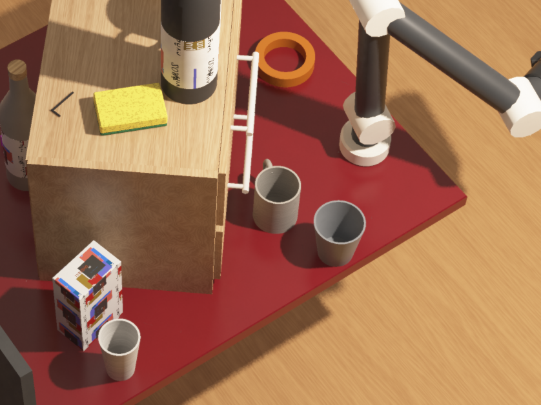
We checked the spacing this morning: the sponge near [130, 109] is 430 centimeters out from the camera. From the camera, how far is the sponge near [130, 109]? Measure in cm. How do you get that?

Distance from the camera = 430.0 cm, as given
Answer: 430.0 cm
